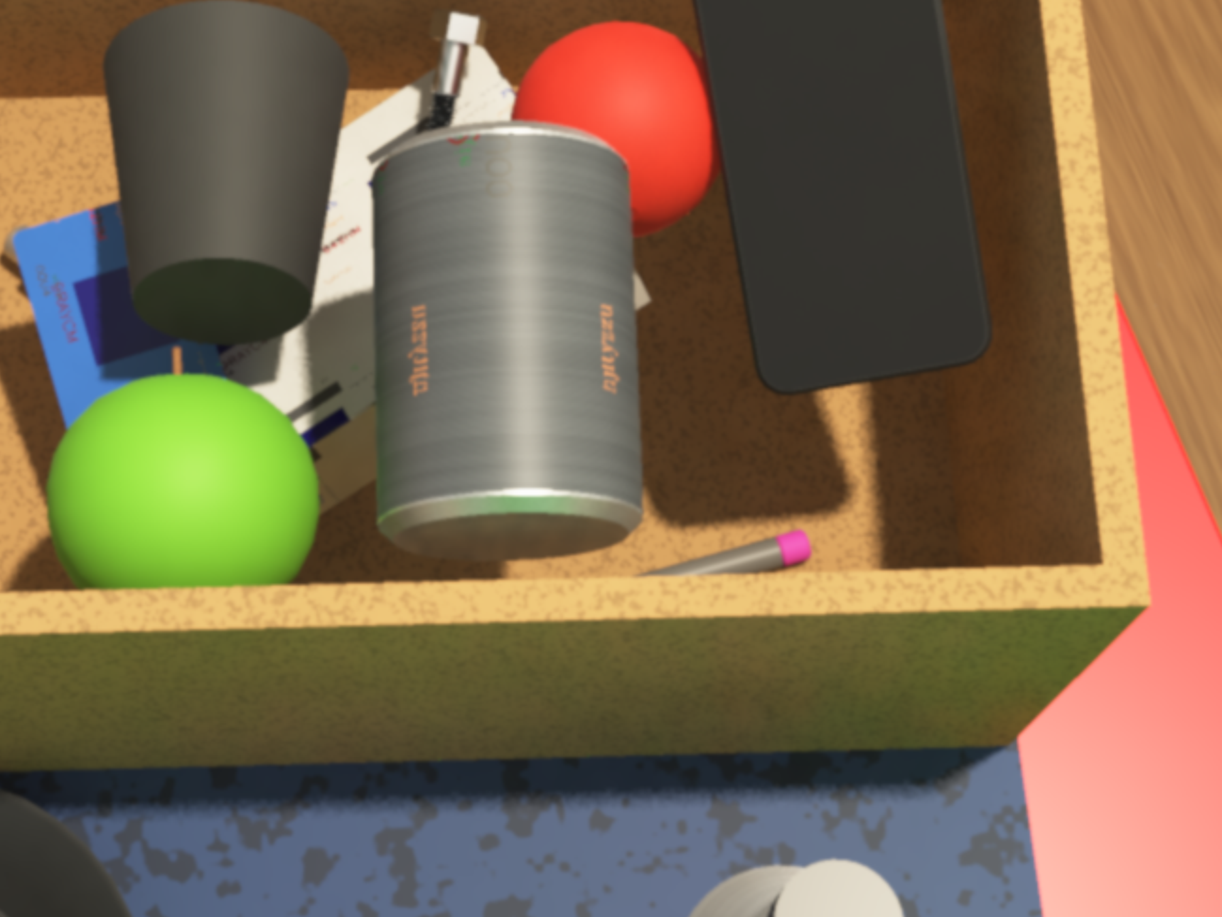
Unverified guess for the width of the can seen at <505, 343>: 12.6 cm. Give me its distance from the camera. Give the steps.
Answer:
Physical size ≈ 7.2 cm
Endpoints: (375, 343), (635, 338)
Size in the image = √((635 - 375)² + (343 - 338)²) = 260 px
Focal length ≈ 2420 px
Distance = focal length × physical size / size in the image = 2420 × 7.2 / 260 = 67.0 cm
